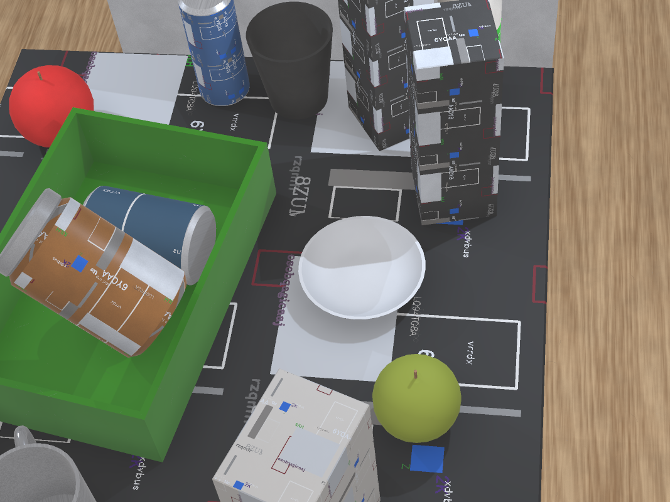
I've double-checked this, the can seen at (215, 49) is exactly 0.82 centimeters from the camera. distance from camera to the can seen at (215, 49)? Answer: 0.82 centimeters can't be right. It looks like about 118.7 centimeters.
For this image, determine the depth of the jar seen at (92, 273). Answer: 94.7 centimeters
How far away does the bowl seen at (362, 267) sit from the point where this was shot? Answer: 111.5 centimeters
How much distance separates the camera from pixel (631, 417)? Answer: 185.5 centimeters
